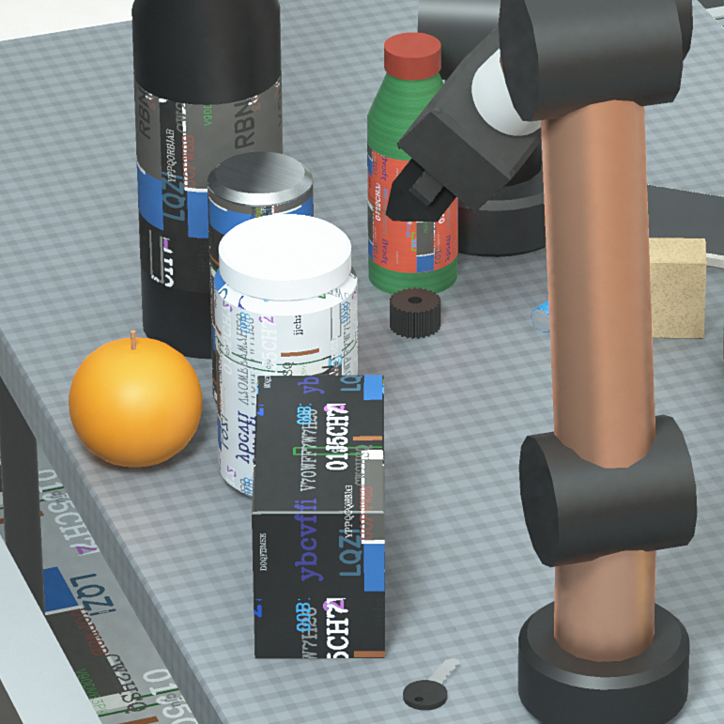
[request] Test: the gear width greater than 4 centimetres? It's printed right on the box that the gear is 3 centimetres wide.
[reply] nope
